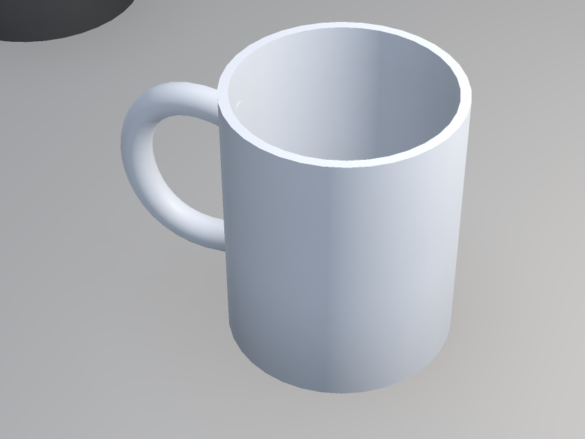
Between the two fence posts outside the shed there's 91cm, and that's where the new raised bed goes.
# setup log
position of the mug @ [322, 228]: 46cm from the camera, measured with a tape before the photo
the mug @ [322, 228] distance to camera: 46cm
